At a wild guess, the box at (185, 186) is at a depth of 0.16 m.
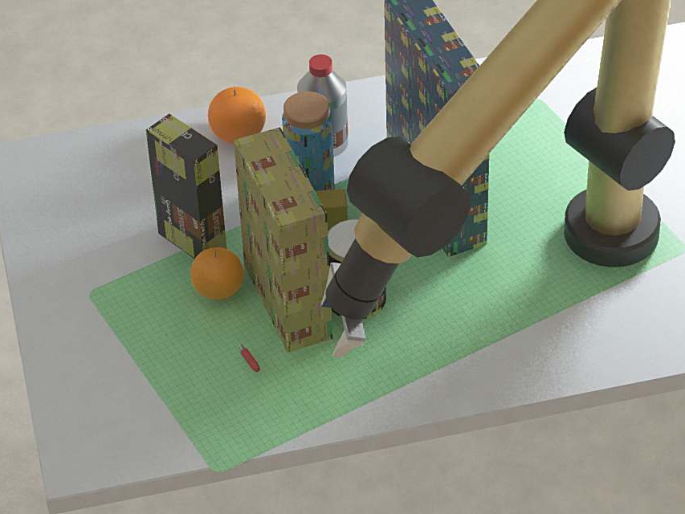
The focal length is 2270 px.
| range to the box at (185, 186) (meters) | 2.79 |
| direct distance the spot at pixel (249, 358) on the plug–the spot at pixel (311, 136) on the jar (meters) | 0.3 |
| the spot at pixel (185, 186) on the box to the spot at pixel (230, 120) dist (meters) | 0.21 |
